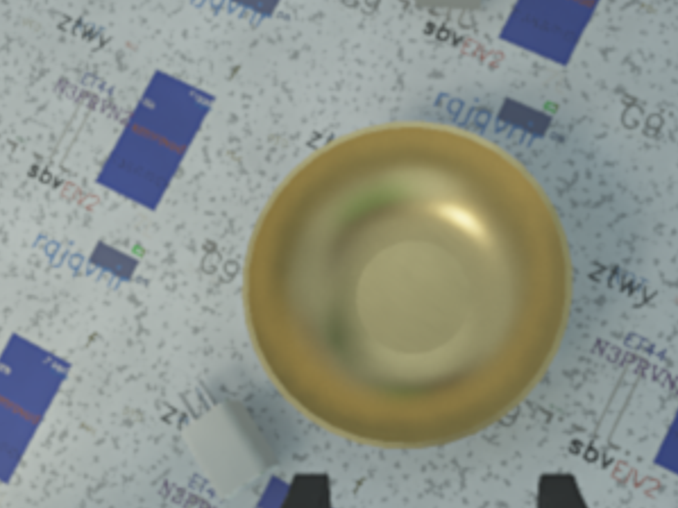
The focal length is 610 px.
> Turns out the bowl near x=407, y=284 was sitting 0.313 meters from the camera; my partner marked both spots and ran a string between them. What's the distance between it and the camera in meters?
0.313
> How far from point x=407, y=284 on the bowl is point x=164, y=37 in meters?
0.199
